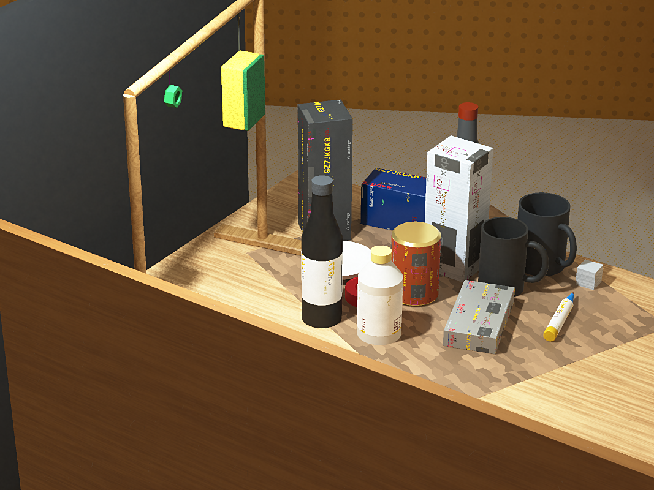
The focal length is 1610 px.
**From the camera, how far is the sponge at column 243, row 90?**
231 centimetres.

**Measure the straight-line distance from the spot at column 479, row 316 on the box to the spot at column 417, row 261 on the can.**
12 centimetres.

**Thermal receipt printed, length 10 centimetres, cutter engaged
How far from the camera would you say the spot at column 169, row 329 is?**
208 centimetres.

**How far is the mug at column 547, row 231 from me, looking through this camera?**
247 centimetres.

